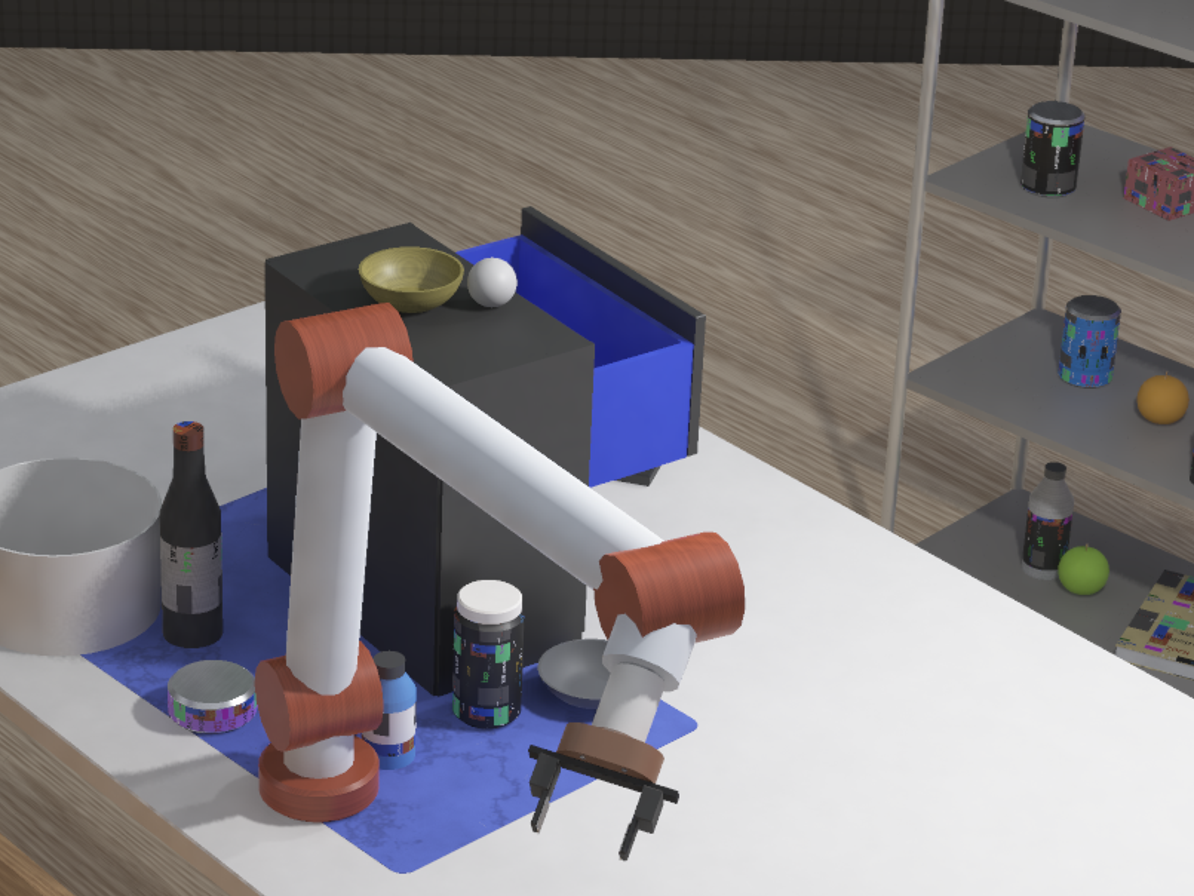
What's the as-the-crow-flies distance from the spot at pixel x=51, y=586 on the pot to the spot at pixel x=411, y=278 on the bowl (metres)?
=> Estimated: 0.46 meters.
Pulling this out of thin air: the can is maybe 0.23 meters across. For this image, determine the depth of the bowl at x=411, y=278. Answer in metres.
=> Looks like 3.24 meters.
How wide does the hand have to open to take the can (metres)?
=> It's about 0.08 meters across.
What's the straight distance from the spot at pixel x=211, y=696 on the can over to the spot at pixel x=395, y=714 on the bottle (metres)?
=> Somewhere around 0.19 meters.
